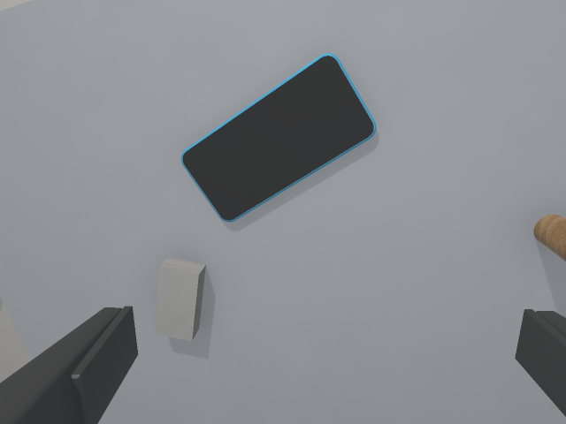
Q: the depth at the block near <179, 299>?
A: 34.8 centimeters
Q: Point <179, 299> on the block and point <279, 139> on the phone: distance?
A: 16.7 centimeters
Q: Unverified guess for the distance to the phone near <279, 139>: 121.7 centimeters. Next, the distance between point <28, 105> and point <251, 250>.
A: 22.5 centimeters
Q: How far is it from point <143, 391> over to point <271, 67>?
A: 34.9 centimeters
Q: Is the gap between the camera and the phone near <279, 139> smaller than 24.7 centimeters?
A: no
